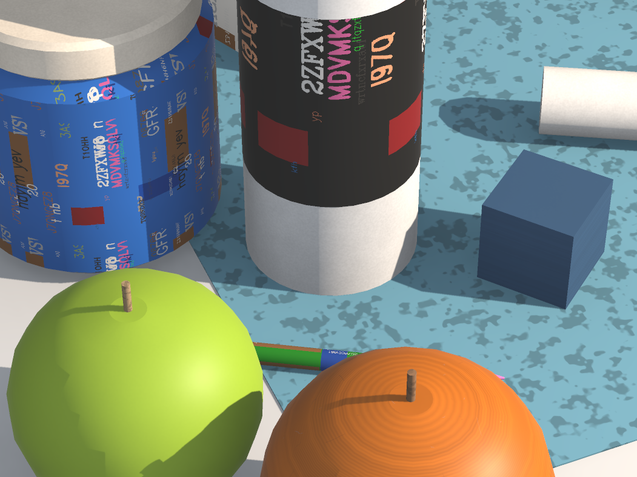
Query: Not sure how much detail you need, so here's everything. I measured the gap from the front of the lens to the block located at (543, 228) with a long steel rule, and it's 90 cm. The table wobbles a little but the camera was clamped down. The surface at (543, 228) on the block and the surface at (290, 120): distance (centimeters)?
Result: 12.8
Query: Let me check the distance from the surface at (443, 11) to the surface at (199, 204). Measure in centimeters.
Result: 22.9
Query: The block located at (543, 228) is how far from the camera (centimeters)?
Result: 90
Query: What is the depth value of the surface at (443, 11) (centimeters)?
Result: 110.1
